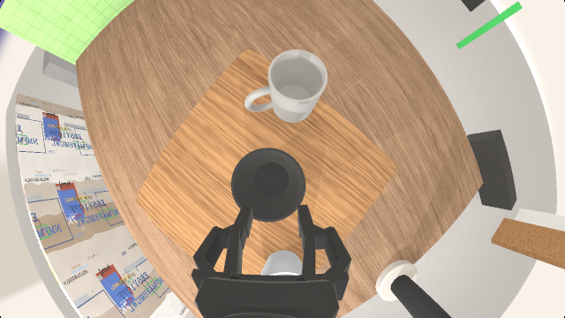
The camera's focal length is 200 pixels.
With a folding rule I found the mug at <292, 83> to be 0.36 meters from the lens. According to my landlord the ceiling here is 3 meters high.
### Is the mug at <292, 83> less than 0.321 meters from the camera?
No.

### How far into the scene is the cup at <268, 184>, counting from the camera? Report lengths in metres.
0.362 meters.

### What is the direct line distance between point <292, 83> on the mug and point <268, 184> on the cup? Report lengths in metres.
0.193 meters.

